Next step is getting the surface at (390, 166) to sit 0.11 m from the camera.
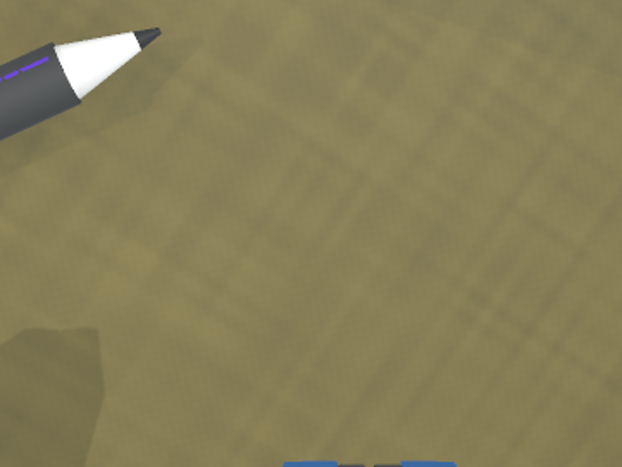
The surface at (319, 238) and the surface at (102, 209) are 0.05 m apart.
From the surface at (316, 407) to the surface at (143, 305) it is 0.05 m.
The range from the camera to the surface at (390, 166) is 0.23 m.
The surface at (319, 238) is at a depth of 0.23 m.
